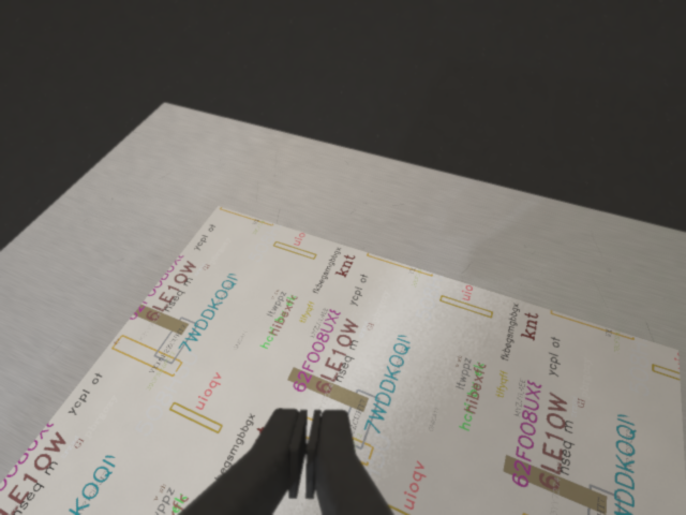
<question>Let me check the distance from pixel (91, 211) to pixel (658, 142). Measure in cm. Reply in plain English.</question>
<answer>The vector from pixel (91, 211) to pixel (658, 142) has a length of 177.8 cm.</answer>
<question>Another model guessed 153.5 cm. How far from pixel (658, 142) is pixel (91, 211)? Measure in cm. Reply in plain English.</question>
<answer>From pixel (91, 211) to pixel (658, 142) it is 177.8 cm.</answer>
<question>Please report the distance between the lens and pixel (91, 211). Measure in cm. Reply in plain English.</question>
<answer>The range from the camera to pixel (91, 211) is 29 cm.</answer>
